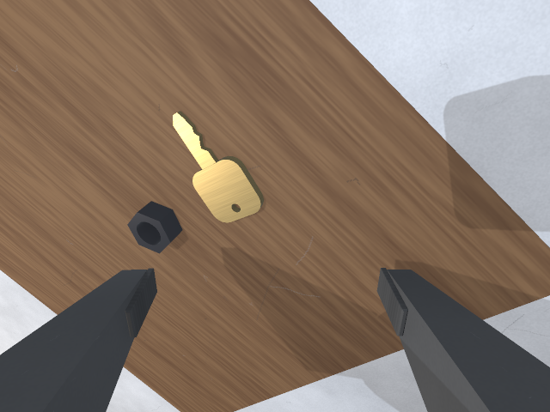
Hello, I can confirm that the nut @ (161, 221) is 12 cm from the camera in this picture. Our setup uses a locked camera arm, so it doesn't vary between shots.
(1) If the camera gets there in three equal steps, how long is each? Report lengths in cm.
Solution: 4 centimetres
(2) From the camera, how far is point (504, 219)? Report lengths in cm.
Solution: approximately 8.8 centimetres
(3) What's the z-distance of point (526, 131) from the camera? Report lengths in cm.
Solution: approximately 7.7 centimetres
